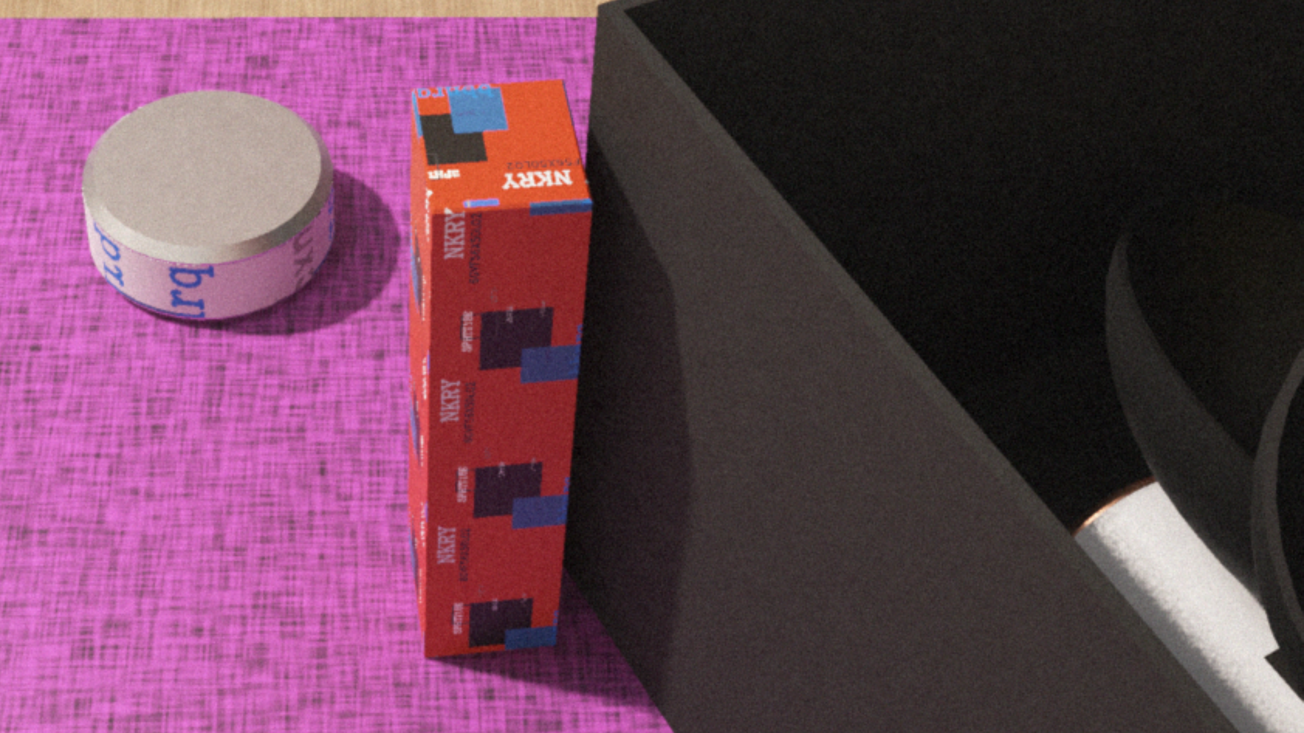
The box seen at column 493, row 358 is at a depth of 600 mm.
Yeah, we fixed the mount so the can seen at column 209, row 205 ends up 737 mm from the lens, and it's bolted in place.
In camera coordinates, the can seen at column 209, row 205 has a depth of 737 mm.
